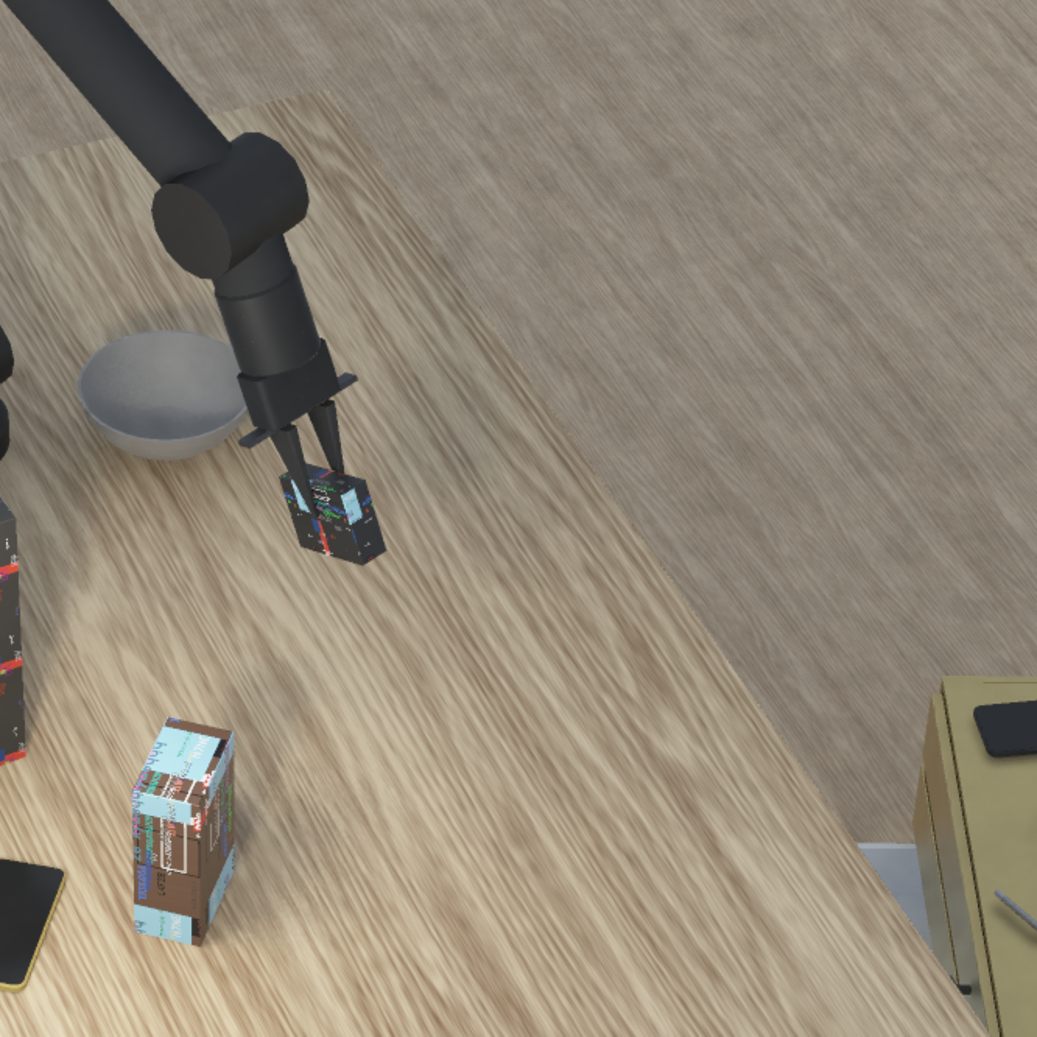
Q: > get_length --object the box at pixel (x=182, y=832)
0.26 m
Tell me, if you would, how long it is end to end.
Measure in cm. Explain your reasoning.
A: Physical span: about 26.0 cm (as stated)
So the length is 26.0 cm.
